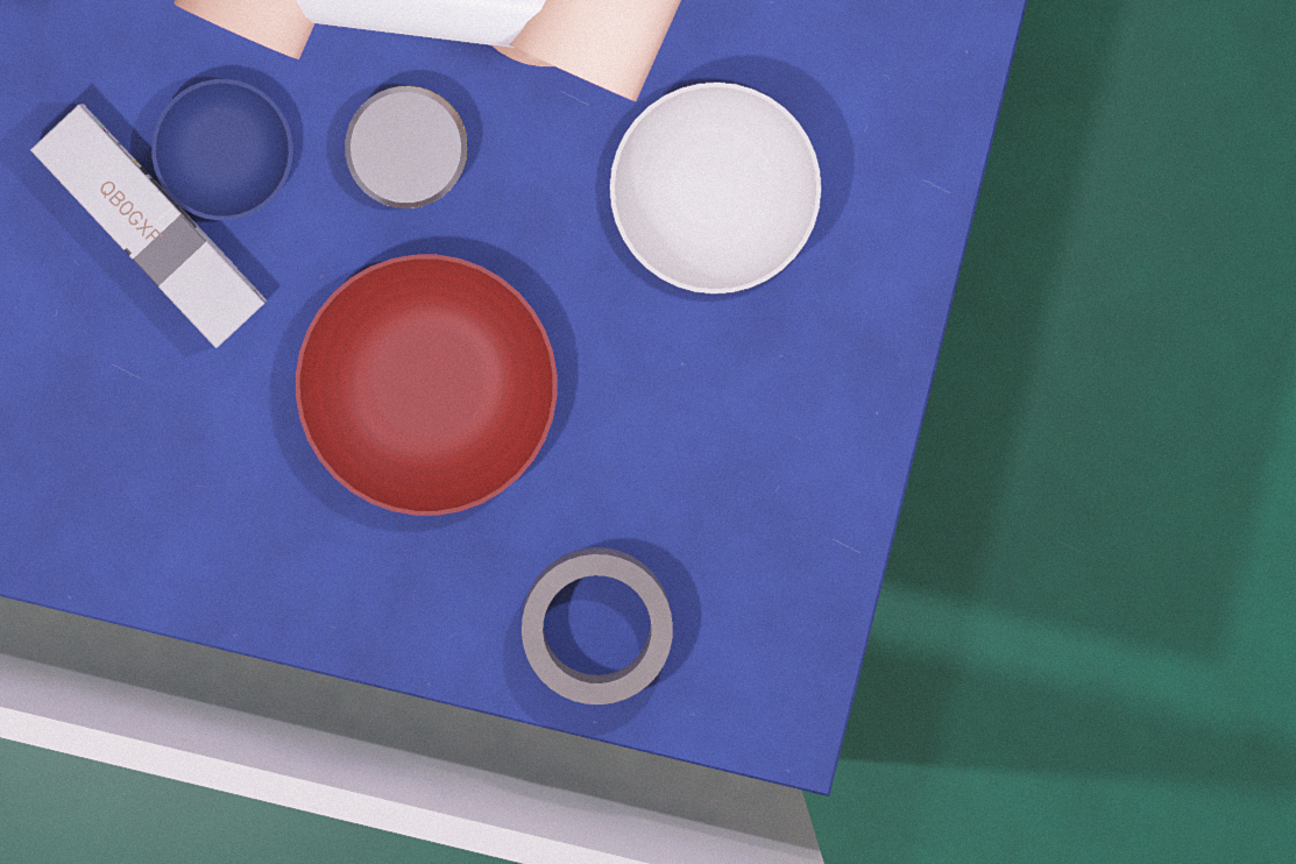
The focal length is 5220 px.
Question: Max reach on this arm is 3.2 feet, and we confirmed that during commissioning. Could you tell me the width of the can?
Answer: 0.3 feet.

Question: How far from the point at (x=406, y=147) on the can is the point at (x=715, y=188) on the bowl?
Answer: 0.7 feet.

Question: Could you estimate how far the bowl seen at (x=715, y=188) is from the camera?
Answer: 12 feet.

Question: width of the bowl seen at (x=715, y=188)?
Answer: 0.5 feet.

